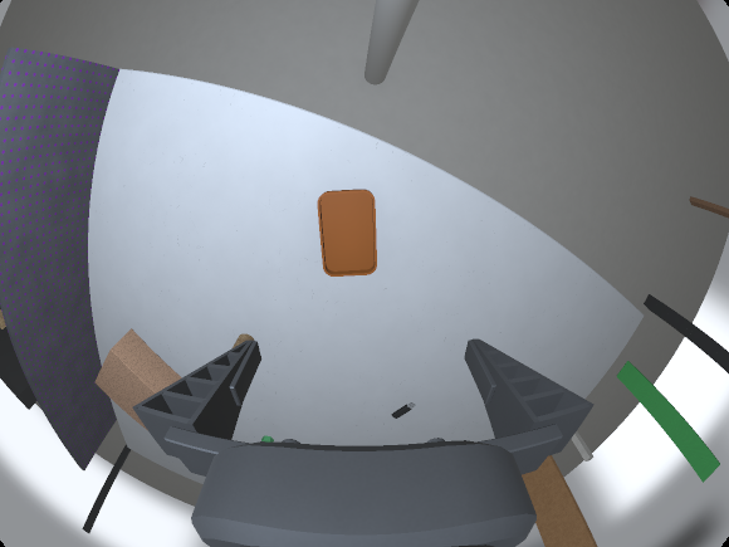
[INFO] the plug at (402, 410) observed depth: 53 centimetres.
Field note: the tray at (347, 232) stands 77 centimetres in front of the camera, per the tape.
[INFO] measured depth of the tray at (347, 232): 77 centimetres.
